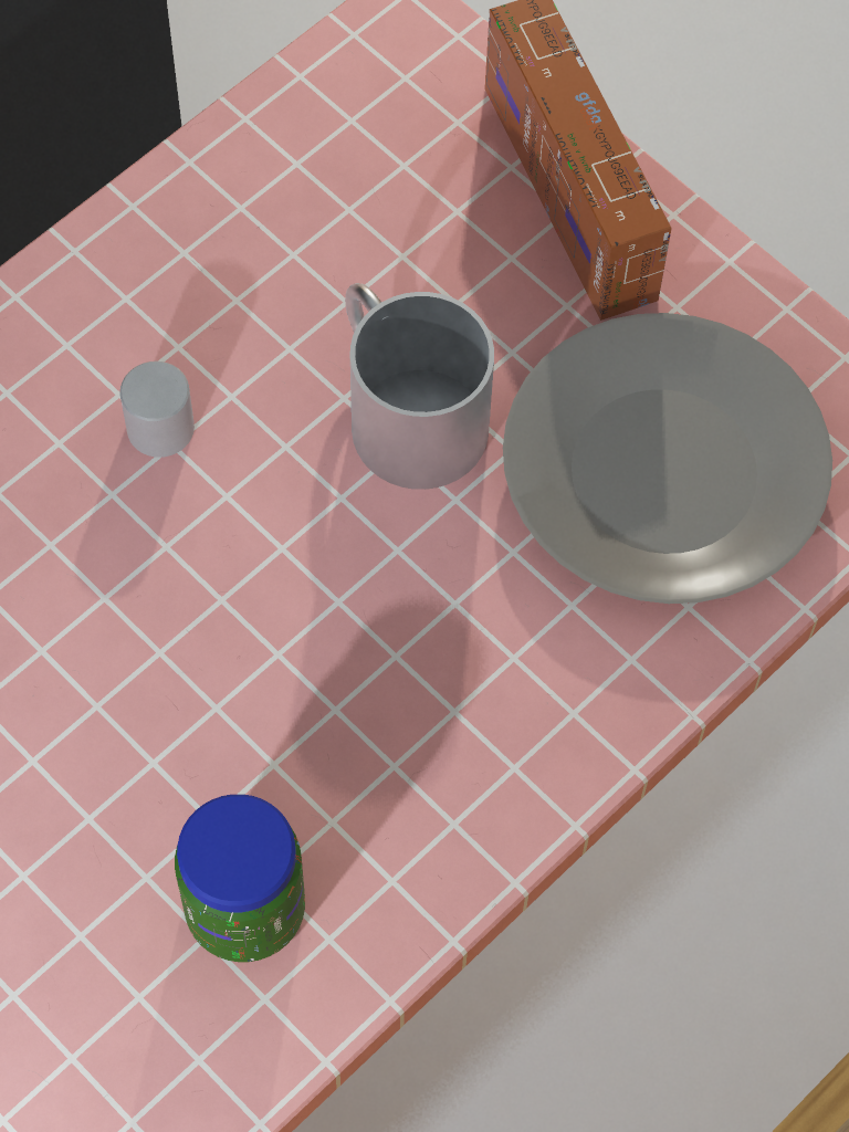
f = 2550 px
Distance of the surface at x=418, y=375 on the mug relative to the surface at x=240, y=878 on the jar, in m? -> 0.4m
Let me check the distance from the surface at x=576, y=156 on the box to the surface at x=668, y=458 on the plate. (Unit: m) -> 0.2m
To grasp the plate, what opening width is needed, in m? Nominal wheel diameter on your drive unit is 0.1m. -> 0.2m
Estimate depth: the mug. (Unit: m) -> 1.6m
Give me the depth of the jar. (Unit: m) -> 1.3m
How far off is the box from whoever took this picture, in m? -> 1.6m
